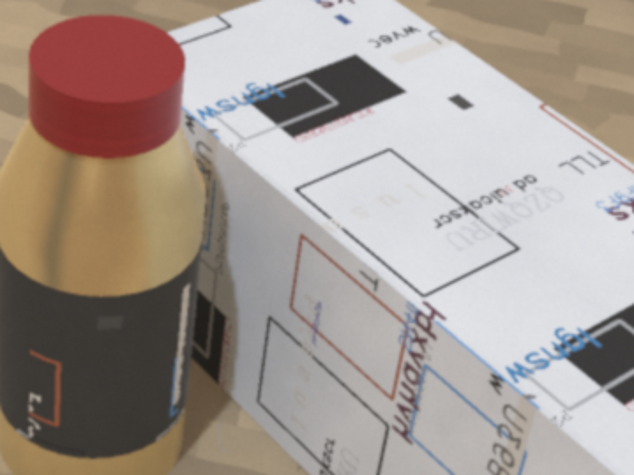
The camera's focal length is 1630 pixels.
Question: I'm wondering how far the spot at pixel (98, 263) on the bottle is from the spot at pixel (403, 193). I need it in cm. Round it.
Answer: 7

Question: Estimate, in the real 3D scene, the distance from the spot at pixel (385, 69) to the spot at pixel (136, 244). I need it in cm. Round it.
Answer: 9

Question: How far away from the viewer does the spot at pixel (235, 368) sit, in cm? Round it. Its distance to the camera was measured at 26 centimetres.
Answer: 26

